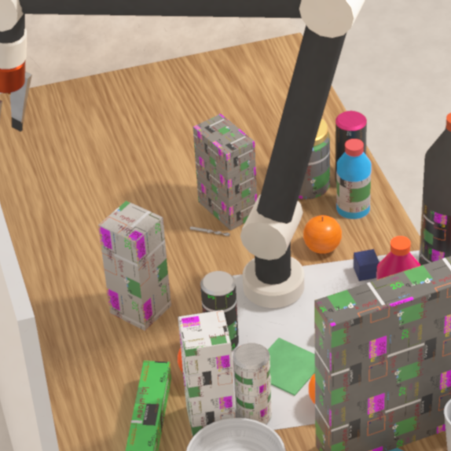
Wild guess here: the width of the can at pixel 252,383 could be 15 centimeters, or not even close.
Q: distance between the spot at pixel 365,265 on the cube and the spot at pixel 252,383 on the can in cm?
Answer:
37 centimeters or so.
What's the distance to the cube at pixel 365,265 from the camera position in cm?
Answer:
About 255 centimeters from the camera.
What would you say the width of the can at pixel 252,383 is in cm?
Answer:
Looks like 5 centimeters.
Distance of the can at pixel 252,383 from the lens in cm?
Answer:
It's roughly 227 centimeters from the lens.
